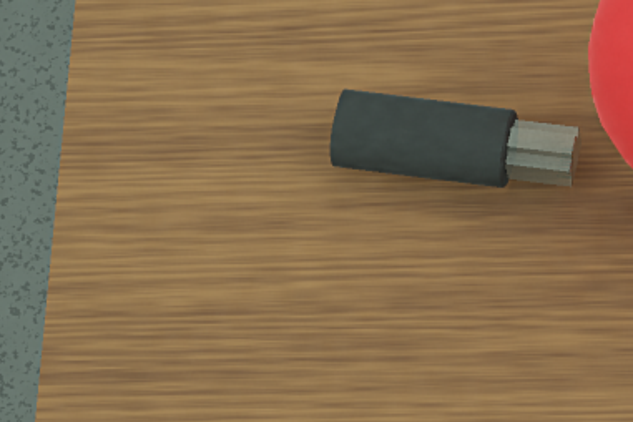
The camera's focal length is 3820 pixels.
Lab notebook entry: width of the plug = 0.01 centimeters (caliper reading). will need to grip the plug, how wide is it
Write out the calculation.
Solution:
0.01 centimeters can't be right, so I'll go by the picture.
Distance from the camera ≈ 85.5 cm
Edge pixels: (450, 179), (460, 103)
Apparent size = √((460 − 450)² + (179 − 103)²) = 77 px
True size = distance from the camera × apparent size ÷ focal length = 85.5 × 77 ÷ 3820 = 1.7 cm
